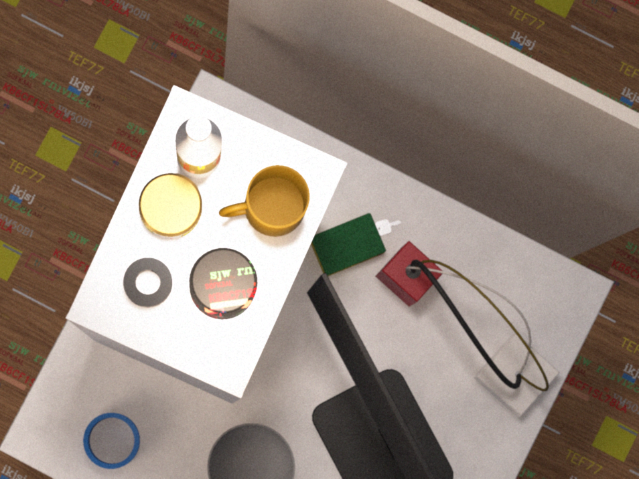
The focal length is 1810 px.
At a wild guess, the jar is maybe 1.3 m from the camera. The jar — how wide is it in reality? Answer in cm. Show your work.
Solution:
Depth ≈ 229.5 cm
Edges: (189, 283), (257, 283)
Apparent size = 257 - 189 = 68 px
True size = depth × apparent size / focal length = 229.5 × 68 / 1810 = 8.6 cm
